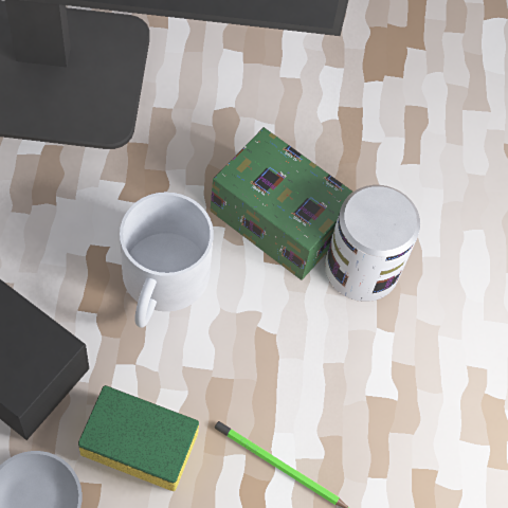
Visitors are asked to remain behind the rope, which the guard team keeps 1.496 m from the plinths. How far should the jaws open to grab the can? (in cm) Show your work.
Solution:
Distance ≈ 107.3 cm
Edge pixels: (334, 230), (409, 255)
Apparent size = √((409 − 334)² + (255 − 230)²) = 79 px
Focal length ≈ 1170 px
Physical size = distance × apparent size / focal length = 107.3 × 79 / 1170 = 7.2 cm
